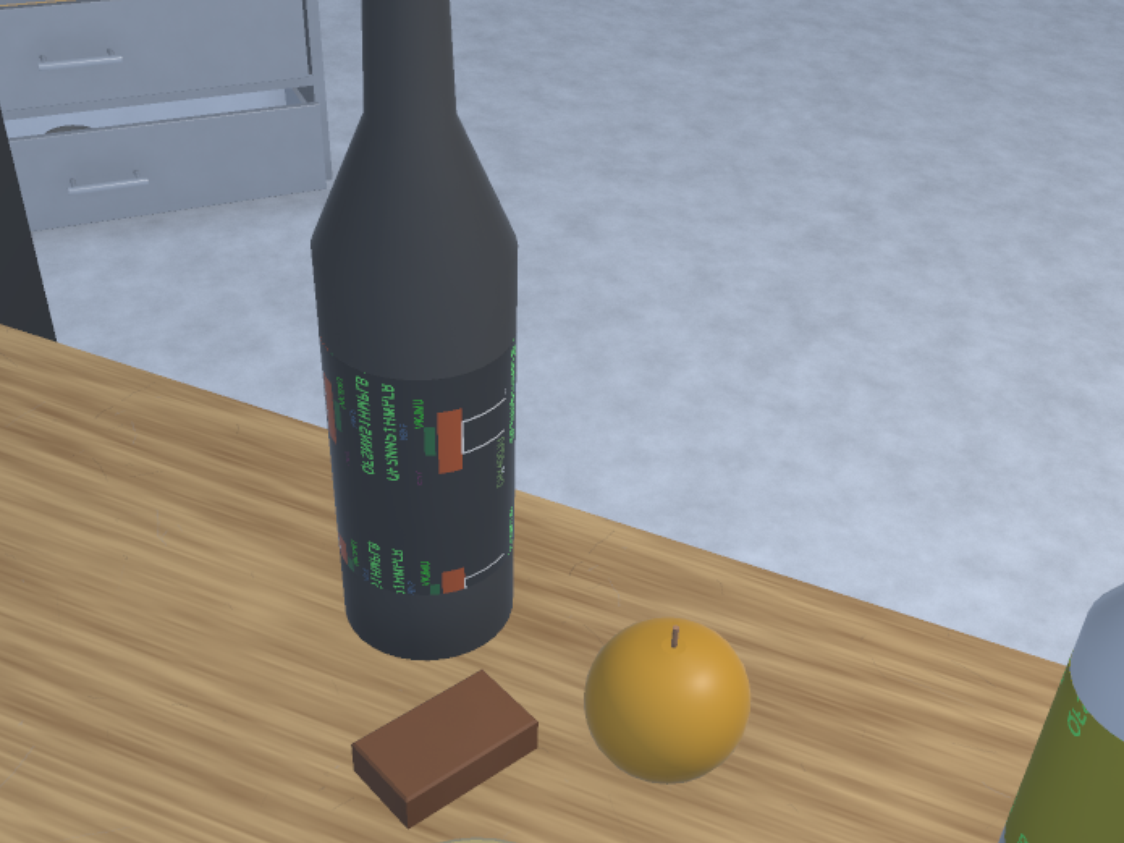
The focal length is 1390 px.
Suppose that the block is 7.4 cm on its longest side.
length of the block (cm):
7.4
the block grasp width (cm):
4.4
